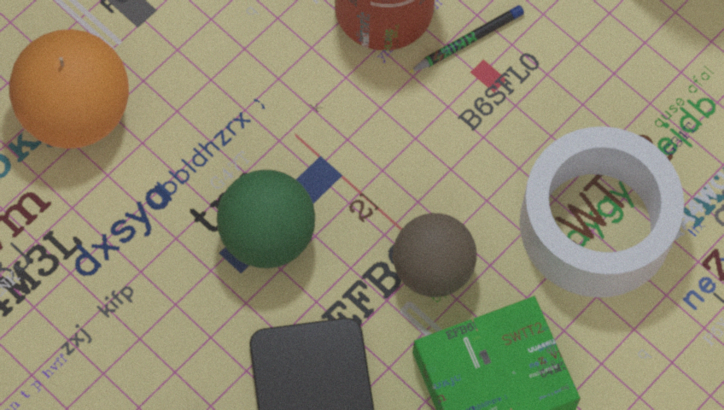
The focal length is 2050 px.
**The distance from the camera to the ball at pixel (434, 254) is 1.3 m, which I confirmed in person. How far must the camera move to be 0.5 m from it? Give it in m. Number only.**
0.8

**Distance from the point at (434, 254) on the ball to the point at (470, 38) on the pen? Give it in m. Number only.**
0.2

